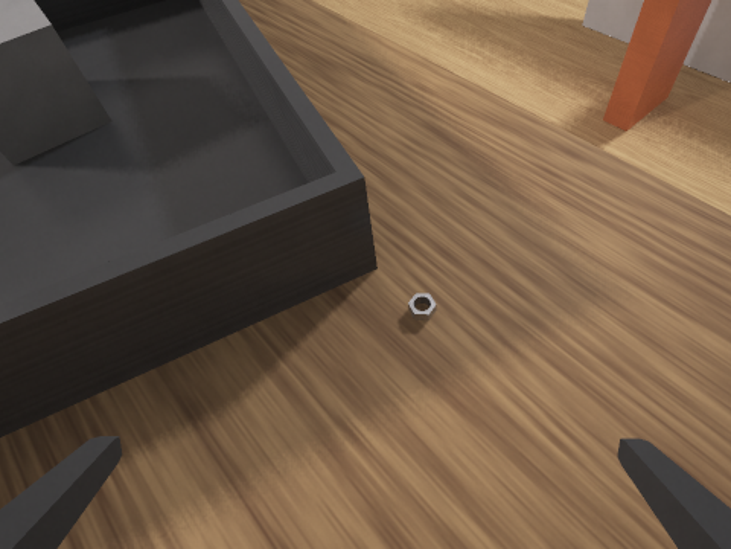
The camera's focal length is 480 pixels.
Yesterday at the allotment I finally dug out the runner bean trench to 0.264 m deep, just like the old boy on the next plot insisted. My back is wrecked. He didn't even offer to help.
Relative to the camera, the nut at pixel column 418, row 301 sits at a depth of 0.195 m.
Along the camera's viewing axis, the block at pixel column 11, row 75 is 0.247 m out.
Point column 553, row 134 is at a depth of 0.248 m.
